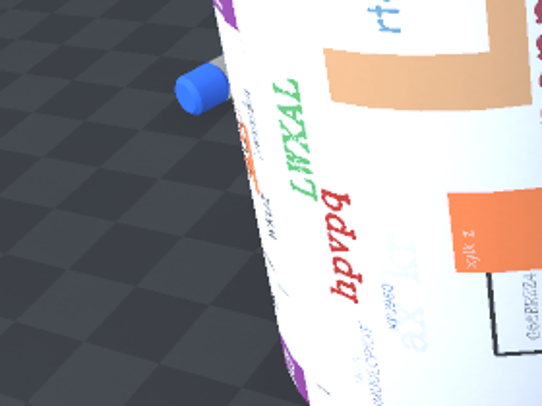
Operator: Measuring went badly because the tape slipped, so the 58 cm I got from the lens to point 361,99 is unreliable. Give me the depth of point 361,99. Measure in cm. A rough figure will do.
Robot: Close to 12 cm.
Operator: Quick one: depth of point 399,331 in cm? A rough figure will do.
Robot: 14 cm from the camera.
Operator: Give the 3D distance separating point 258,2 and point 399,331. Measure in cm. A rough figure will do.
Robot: Somewhere around 4 cm.
